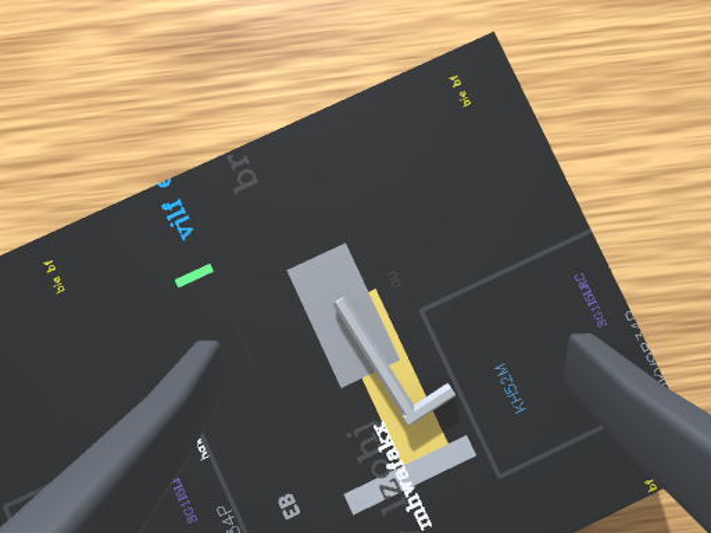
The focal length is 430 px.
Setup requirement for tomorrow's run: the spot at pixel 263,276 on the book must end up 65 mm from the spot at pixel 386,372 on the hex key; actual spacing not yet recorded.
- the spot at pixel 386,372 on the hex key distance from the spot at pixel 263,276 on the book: 52 mm
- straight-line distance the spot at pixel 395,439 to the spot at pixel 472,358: 37 mm
